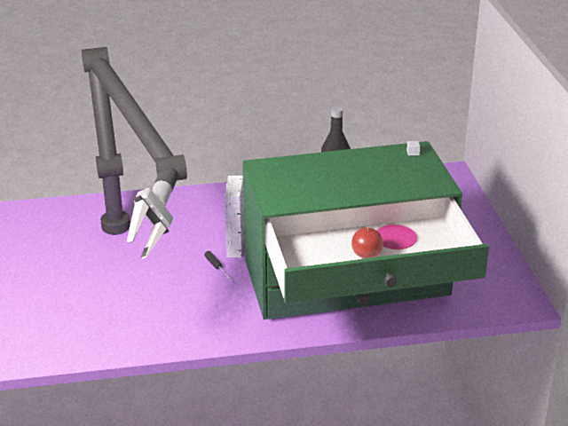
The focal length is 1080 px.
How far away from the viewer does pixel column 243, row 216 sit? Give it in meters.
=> Approx. 2.71m
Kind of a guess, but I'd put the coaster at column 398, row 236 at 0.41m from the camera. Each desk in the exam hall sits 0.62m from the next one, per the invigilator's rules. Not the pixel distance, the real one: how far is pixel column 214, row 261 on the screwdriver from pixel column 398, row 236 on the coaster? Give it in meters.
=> Approx. 0.49m
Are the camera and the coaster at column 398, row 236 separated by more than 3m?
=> No
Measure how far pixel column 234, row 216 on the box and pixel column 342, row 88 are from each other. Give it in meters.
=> Approx. 2.48m
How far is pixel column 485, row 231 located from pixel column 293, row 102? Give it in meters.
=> Approx. 2.22m
